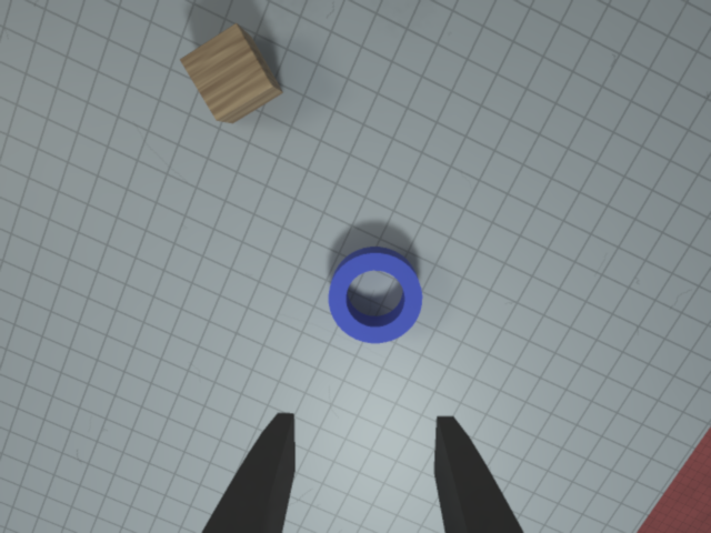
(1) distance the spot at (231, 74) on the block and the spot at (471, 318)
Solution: Approximately 183 mm.
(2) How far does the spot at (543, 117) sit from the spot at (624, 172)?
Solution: It comes to 54 mm.
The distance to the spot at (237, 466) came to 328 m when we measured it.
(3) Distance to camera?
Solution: That 328 m doesn't fit this picture. I'd estimate 328 mm.
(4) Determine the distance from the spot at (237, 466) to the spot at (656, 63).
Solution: Somewhere around 332 mm.
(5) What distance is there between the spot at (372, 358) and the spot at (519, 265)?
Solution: Roughly 100 mm.
